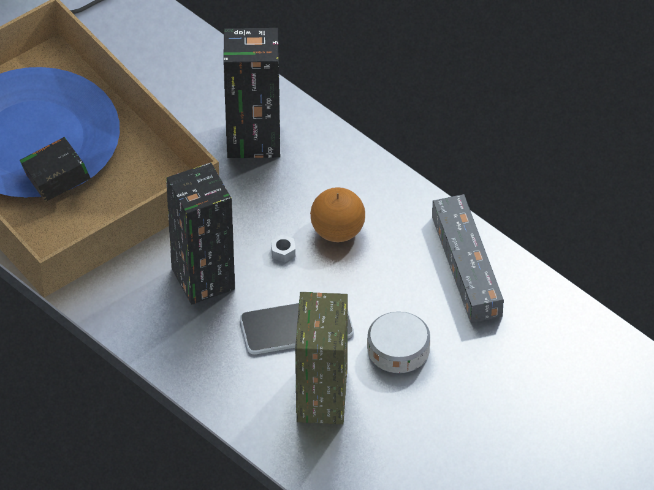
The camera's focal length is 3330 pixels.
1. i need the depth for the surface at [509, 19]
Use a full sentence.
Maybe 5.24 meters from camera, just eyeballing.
The depth of the surface at [509, 19] is 6.19 meters.
